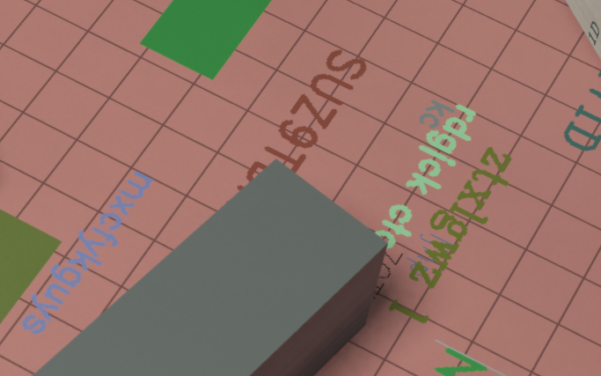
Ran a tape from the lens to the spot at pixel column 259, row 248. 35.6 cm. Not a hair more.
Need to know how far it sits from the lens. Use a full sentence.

The camera sees the spot at pixel column 259, row 248 at a depth of 35.6 cm.

